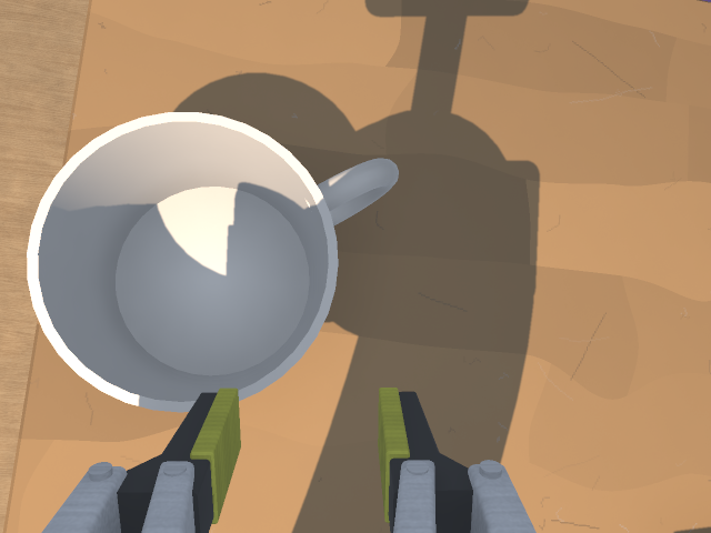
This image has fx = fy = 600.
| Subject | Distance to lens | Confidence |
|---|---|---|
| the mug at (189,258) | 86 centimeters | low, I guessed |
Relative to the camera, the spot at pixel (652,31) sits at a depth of 31.2 centimeters.
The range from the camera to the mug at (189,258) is 26.4 centimeters.
